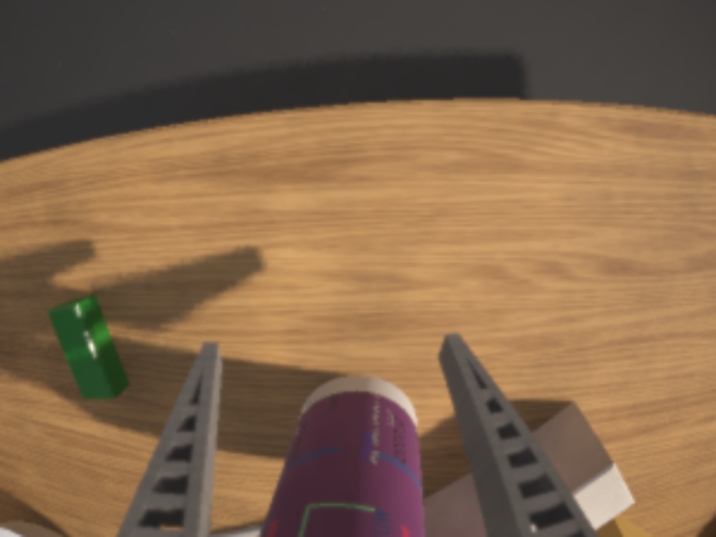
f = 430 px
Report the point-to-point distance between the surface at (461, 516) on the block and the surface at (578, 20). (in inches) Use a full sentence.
From the surface at (461, 516) on the block to the surface at (578, 20) it is 39.3 inches.
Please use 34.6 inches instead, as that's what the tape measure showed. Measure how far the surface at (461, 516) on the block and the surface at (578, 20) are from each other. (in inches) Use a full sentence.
The vector from the surface at (461, 516) on the block to the surface at (578, 20) has a length of 34.6 inches.
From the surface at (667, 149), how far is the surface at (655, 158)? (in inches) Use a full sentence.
Between the surface at (667, 149) and the surface at (655, 158), the distance is 0.3 inches.
